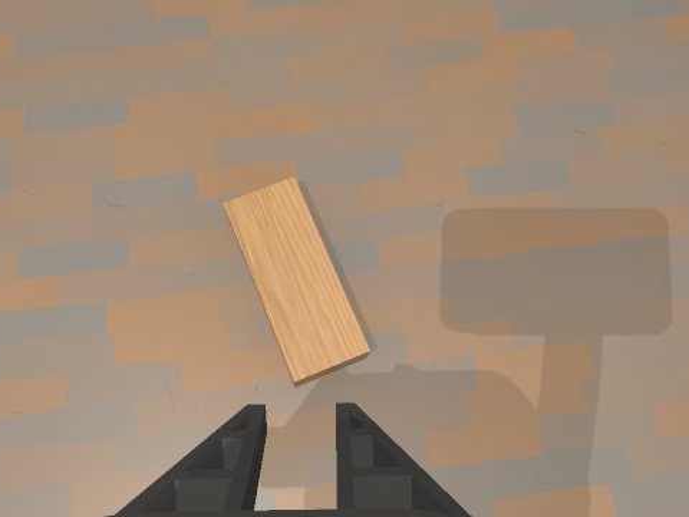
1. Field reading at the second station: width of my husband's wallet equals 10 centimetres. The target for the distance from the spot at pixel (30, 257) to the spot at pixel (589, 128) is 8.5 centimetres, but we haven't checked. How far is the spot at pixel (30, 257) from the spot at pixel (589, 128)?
26.2 centimetres
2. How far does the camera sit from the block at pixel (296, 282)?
26.9 centimetres
